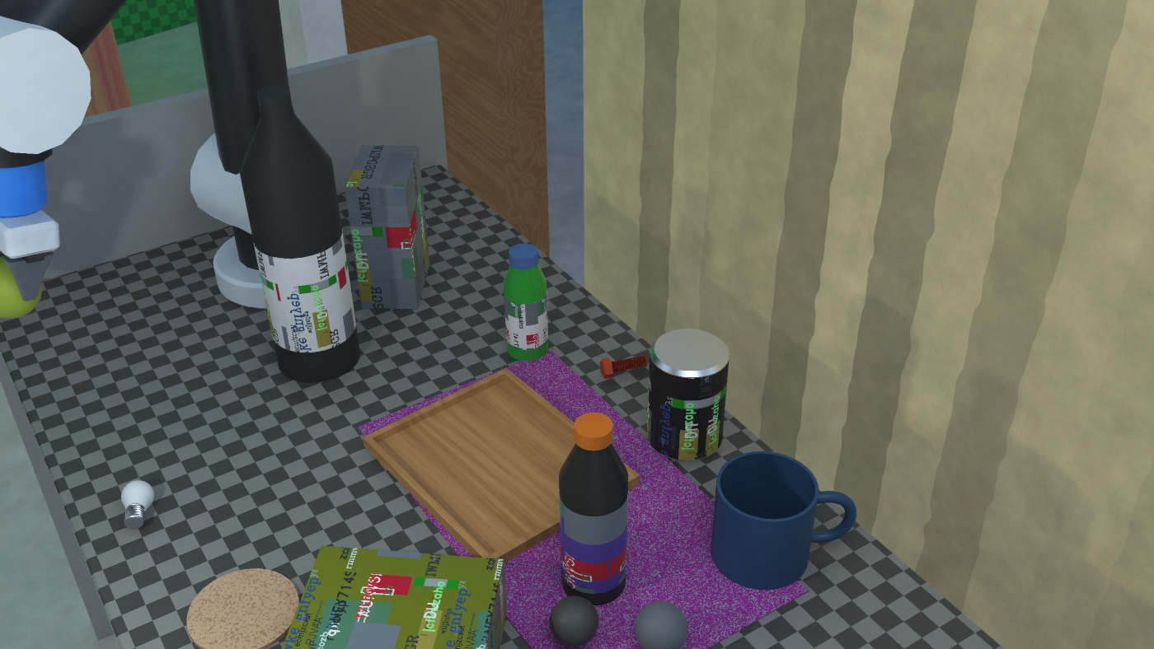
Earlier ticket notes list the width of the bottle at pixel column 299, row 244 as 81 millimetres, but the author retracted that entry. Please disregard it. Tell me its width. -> 86 millimetres
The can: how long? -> 126 millimetres
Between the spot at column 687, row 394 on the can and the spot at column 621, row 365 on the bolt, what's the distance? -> 170 millimetres
